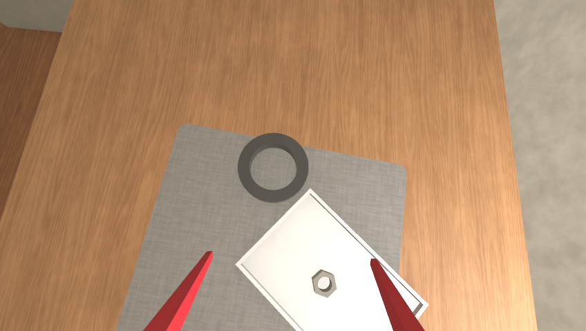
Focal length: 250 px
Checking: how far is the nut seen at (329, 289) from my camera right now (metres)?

0.371 m.

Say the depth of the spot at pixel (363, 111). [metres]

0.457 m.

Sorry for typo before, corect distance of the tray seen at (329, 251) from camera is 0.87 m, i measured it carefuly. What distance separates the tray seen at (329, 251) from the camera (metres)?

0.87 m.

